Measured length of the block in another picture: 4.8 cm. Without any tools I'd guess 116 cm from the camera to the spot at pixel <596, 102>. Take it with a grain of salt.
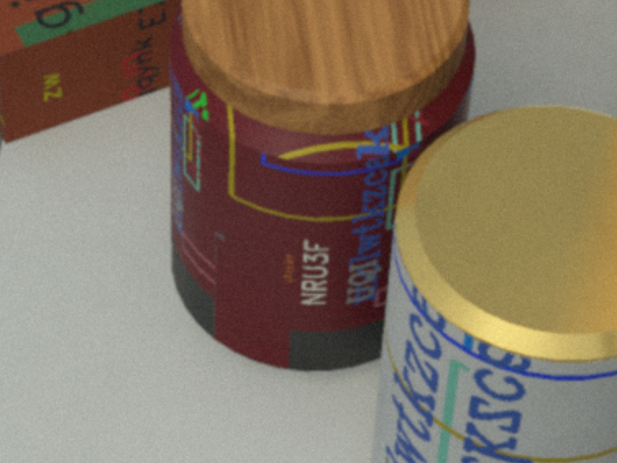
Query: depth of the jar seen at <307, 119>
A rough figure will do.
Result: 62 cm.
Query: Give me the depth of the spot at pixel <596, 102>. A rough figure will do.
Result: 76 cm.
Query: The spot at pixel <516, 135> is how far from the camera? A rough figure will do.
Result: 61 cm.
